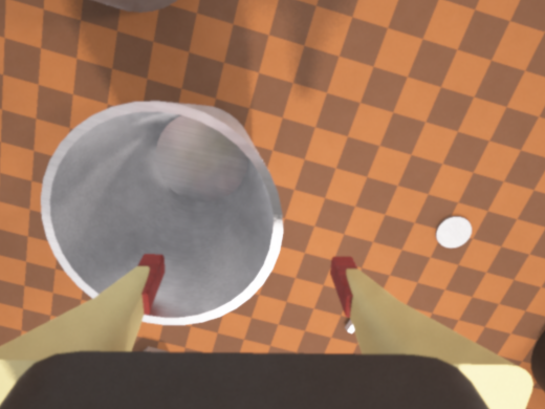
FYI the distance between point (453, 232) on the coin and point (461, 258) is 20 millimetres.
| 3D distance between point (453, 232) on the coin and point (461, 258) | 20 millimetres |
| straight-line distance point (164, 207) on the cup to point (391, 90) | 129 millimetres |
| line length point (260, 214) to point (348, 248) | 95 millimetres |
